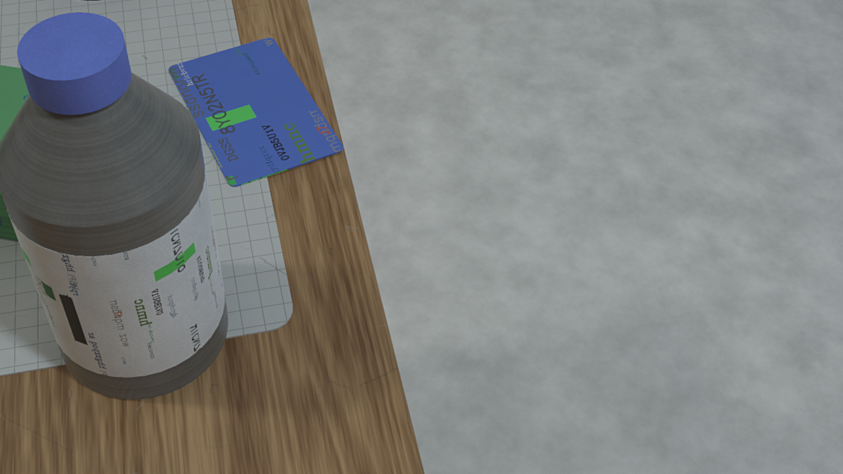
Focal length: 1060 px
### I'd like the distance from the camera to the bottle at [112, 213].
31.3cm

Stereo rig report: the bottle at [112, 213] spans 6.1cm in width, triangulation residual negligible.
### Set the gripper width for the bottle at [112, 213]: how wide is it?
6.1cm

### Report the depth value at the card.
48.2cm

